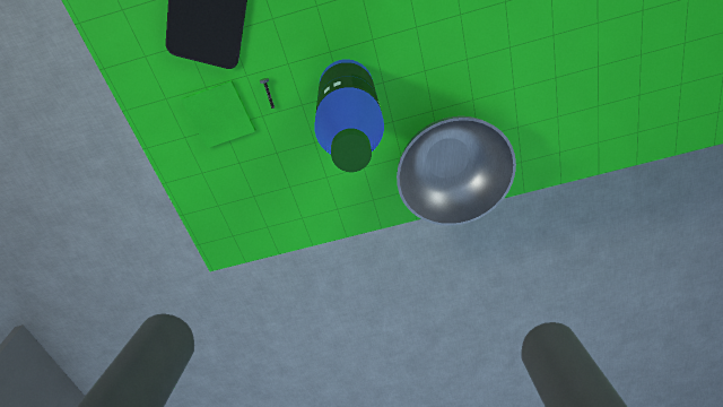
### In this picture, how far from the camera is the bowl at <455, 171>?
about 54.6 cm

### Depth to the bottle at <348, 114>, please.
about 35.8 cm

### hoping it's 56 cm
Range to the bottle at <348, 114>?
about 35.8 cm

